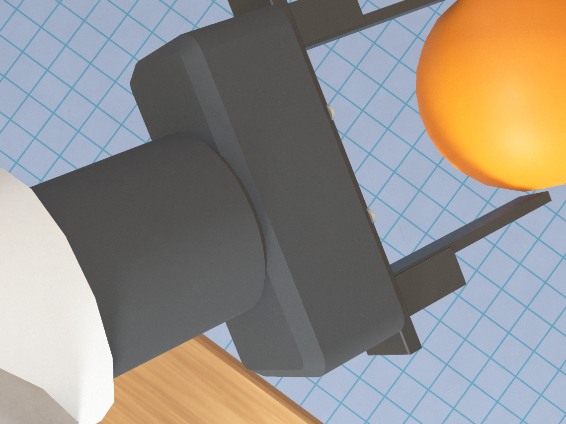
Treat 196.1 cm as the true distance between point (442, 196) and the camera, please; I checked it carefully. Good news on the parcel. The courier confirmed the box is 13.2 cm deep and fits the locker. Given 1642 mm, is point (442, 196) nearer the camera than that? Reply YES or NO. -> NO.
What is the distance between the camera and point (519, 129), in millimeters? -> 470
